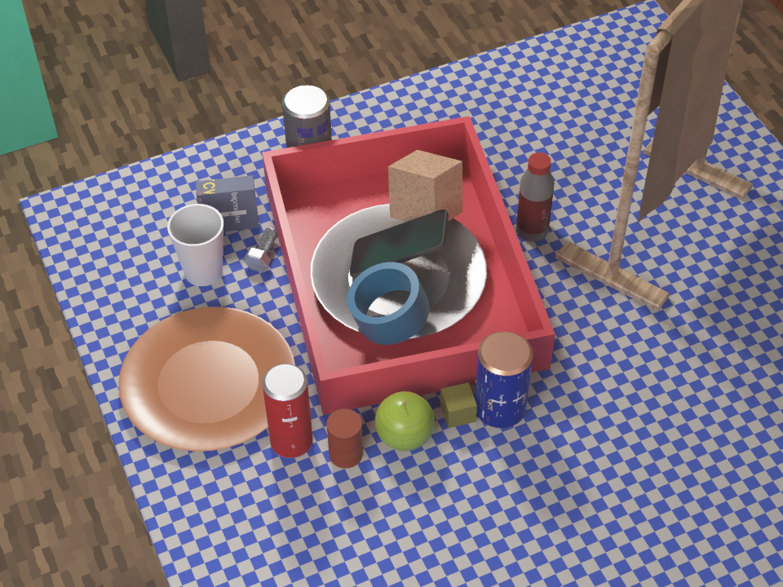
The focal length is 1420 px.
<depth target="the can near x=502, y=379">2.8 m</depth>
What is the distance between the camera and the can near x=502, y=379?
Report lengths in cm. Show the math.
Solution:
Depth = 280.0 cm (as stated)
There's nothing to calculate: the depth is 280.0 cm.
